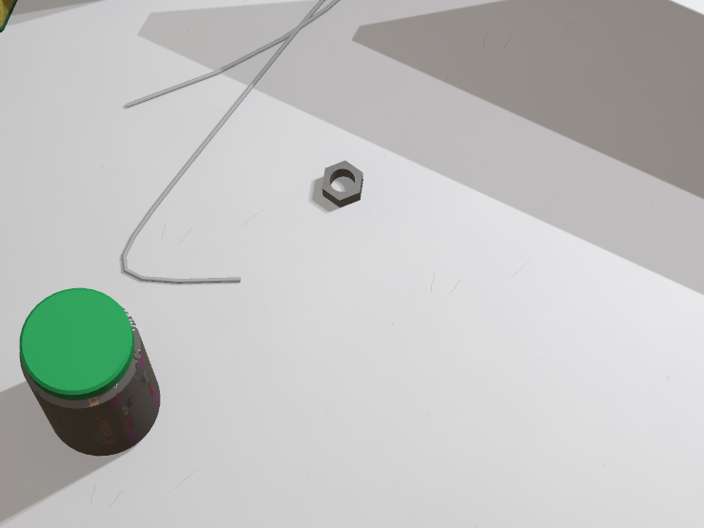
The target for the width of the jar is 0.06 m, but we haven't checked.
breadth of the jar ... 0.07 m
